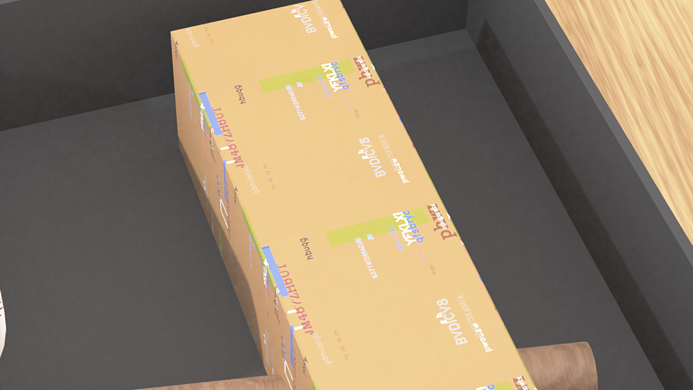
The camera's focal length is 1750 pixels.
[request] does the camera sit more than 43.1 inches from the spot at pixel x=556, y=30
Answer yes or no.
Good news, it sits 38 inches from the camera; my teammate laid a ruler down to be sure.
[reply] no
